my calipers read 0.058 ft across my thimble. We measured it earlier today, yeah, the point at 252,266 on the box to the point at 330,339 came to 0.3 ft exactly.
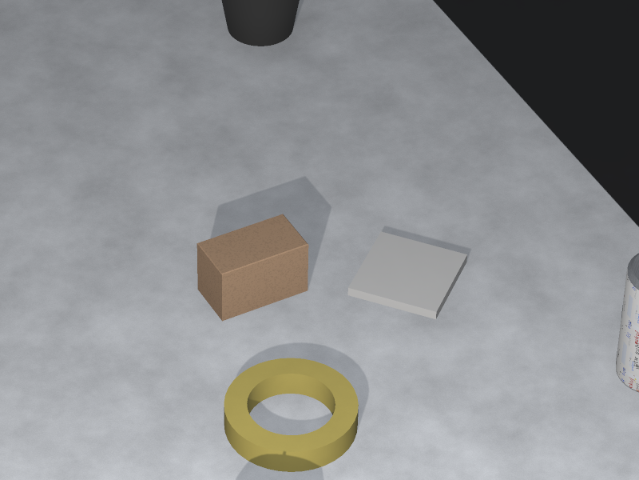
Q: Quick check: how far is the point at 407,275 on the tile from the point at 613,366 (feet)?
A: Approx. 0.7 ft
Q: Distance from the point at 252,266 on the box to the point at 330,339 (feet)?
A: 0.3 ft
